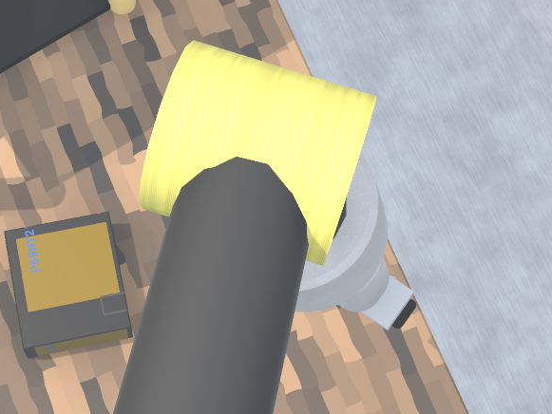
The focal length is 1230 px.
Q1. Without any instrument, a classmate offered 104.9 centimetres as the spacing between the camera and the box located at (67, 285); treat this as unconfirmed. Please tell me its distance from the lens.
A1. 82 centimetres

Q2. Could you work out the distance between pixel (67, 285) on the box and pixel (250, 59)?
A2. 41.6 centimetres

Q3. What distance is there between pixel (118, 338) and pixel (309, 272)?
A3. 35.6 centimetres

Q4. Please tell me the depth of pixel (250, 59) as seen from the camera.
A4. 44 centimetres

